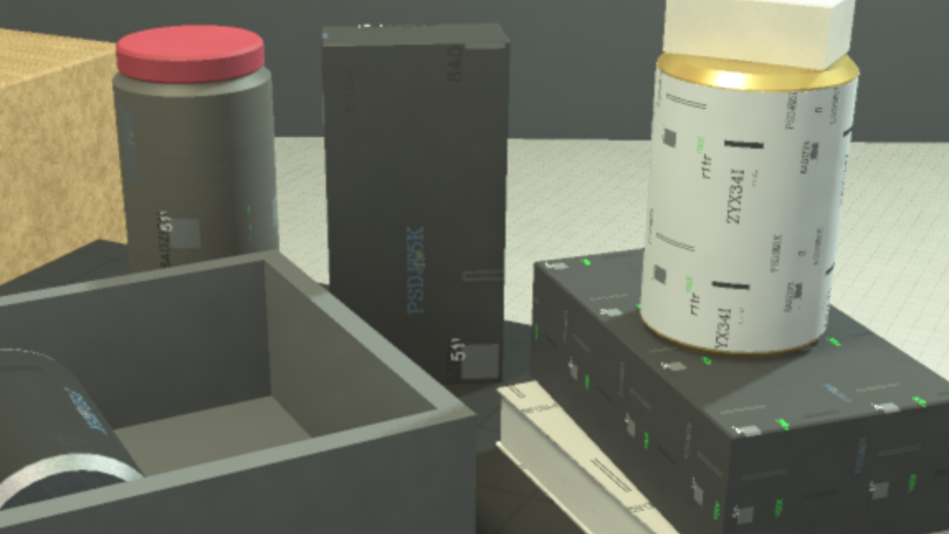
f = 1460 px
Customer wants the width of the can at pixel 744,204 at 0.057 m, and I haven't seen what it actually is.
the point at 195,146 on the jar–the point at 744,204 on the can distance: 0.346 m
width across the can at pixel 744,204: 0.071 m
